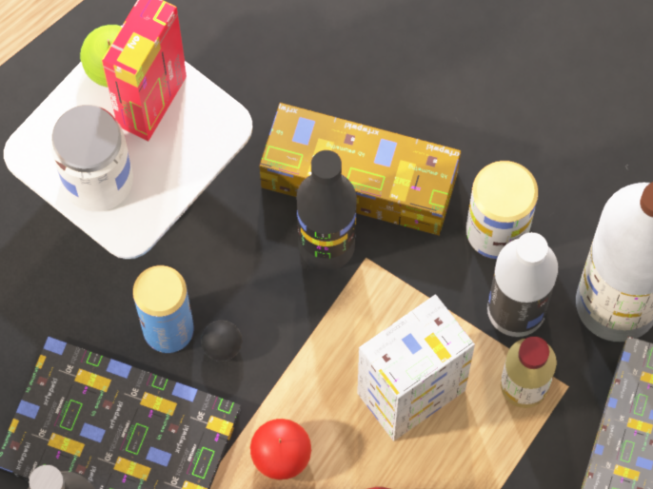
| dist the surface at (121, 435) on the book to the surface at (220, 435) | 0.1 meters |
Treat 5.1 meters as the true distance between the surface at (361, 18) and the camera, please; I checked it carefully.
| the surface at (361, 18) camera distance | 5.1 meters |
